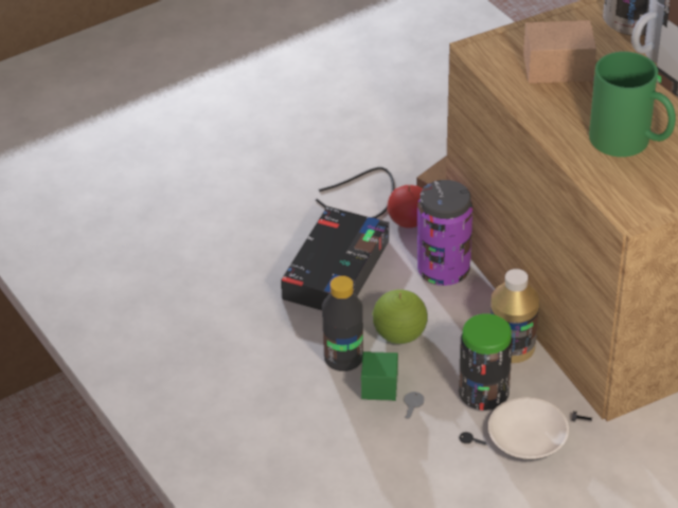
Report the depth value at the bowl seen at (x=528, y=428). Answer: 243 cm
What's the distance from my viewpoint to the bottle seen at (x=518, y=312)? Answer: 246 cm
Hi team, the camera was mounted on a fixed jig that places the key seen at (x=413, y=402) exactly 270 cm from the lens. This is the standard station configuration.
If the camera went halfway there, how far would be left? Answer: 135 cm
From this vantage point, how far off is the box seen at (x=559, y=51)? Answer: 262 cm
